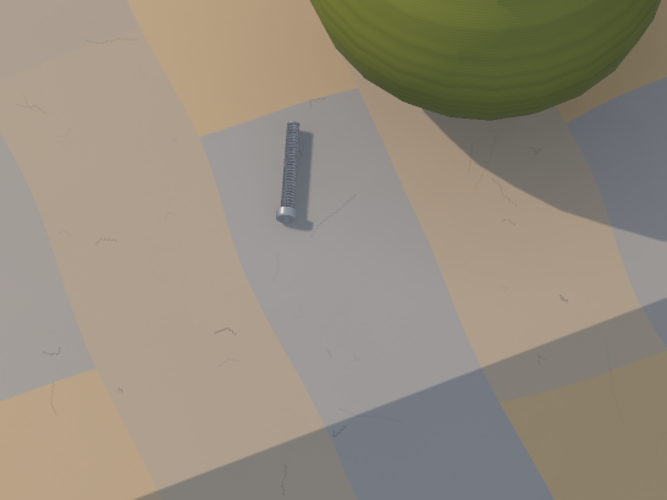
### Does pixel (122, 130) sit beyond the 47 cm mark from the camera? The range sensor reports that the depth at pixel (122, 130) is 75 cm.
Yes

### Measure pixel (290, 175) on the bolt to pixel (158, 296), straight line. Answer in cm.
About 4.6 cm

